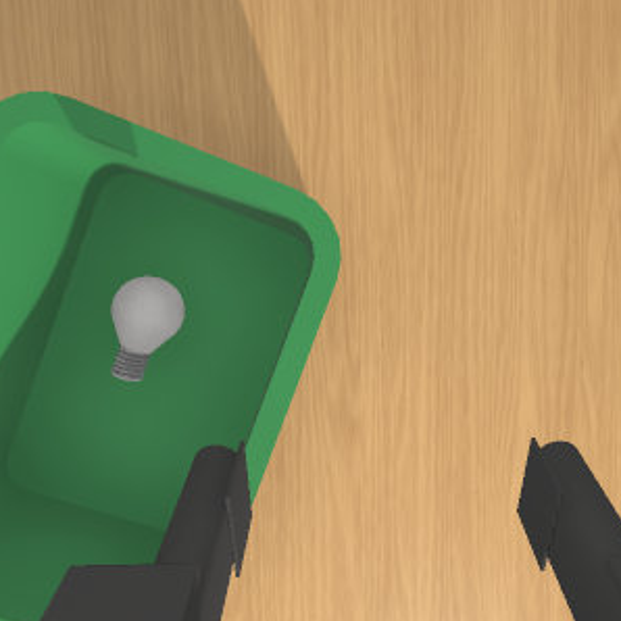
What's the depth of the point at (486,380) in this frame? ~0.227 meters
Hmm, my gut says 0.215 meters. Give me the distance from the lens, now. ~0.227 meters
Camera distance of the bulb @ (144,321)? ~0.195 meters
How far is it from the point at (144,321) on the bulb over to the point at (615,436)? ~0.215 meters
